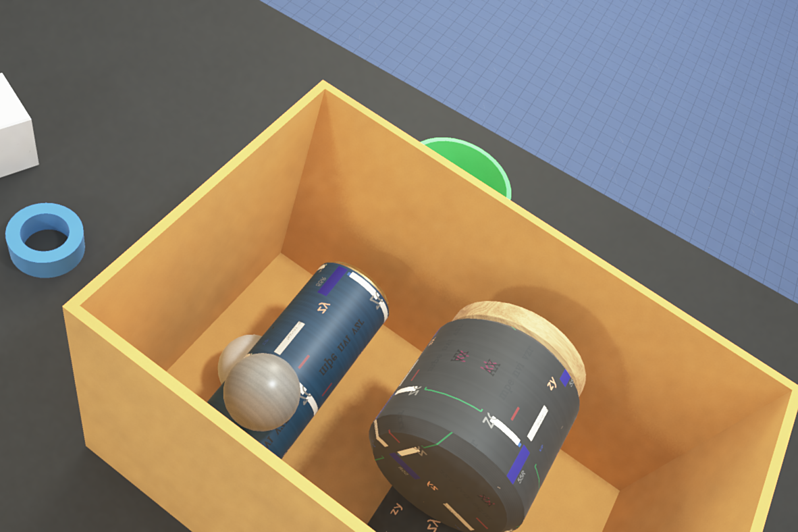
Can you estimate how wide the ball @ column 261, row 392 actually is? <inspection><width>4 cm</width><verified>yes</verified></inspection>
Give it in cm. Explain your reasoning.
Actual size = 4.0 cm (from the question)
There's nothing to calculate: the width is 4.0 cm.
